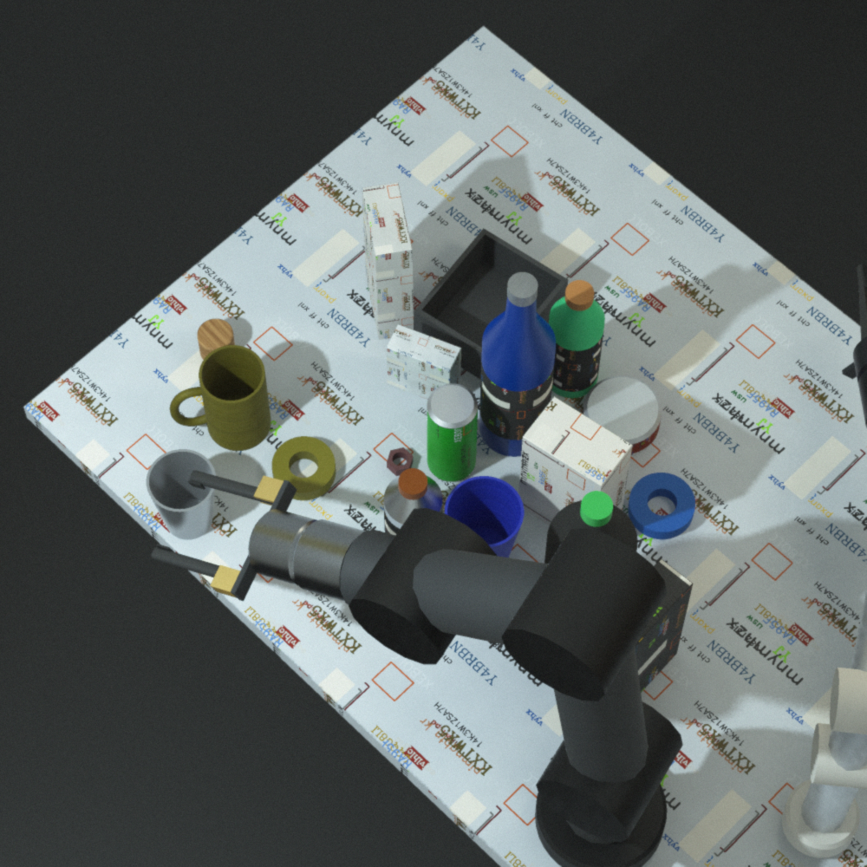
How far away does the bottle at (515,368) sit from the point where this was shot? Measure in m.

2.51 m

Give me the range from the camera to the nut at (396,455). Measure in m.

2.67 m

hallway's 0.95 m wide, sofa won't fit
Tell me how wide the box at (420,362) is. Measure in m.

0.09 m

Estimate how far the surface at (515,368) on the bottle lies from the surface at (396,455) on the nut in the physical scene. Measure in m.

0.22 m

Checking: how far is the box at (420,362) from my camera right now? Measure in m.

2.64 m

